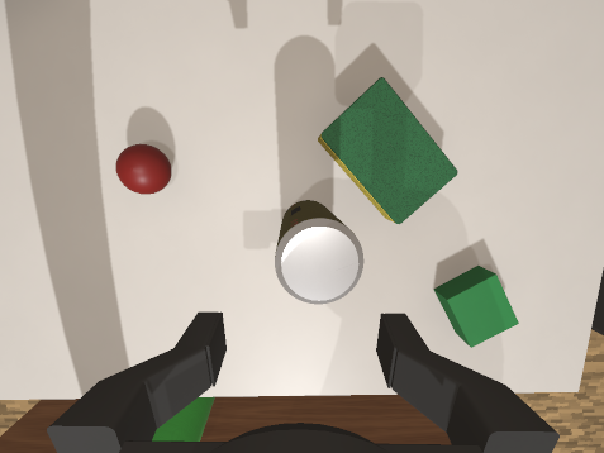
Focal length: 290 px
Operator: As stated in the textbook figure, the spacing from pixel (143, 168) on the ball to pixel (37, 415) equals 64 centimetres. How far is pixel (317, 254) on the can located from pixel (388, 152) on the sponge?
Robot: 10.7 centimetres
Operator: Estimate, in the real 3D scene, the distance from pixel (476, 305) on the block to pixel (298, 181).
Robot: 17 centimetres
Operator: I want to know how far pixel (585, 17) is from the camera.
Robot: 21.5 centimetres
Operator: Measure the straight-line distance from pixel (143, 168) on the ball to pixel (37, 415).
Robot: 64 centimetres
